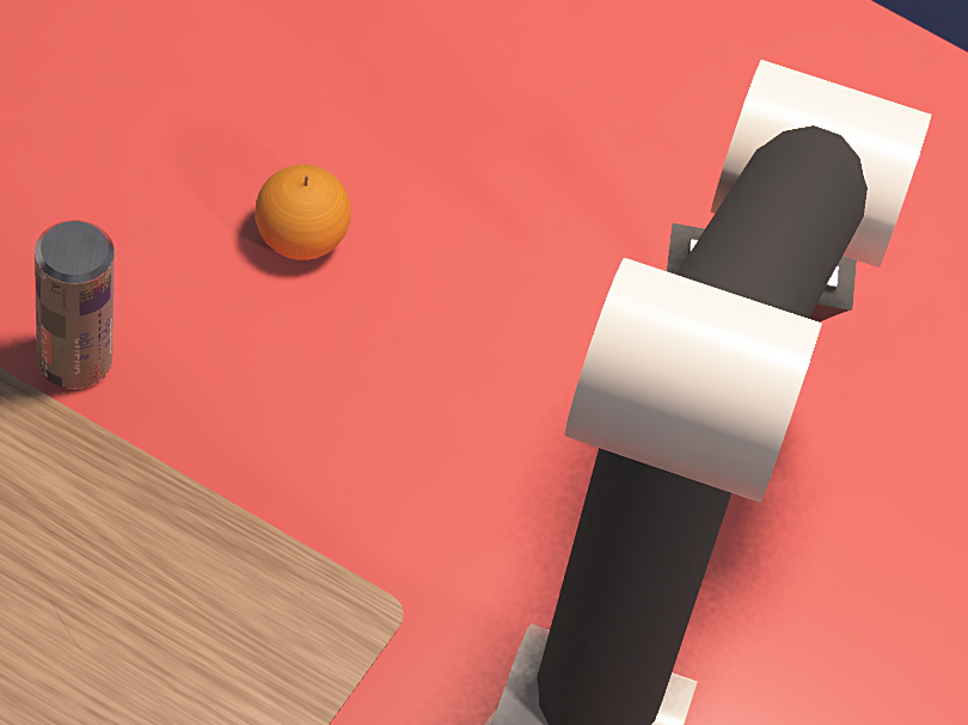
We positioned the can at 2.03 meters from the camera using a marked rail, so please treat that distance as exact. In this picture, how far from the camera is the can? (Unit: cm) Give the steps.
Depth = 203.0 cm (given)
No estimate is needed, so the answer is 203.0 cm.
